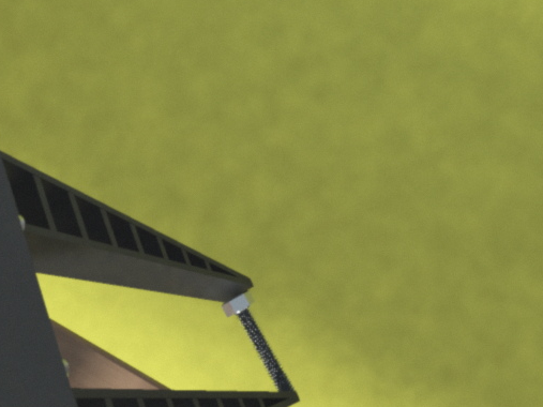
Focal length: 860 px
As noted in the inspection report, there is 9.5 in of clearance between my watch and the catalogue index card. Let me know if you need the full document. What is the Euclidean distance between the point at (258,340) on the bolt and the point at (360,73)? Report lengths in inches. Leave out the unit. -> 52.4
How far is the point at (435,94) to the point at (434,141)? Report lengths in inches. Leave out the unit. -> 3.4
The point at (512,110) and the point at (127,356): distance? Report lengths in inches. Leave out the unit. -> 31.9
